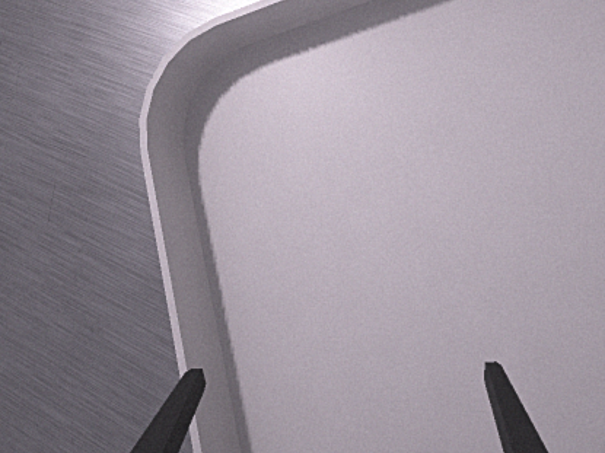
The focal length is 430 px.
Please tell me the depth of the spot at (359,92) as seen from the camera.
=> 17.2 centimetres
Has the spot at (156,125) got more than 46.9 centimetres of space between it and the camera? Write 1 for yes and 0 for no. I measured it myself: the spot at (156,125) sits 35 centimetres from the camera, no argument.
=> 0
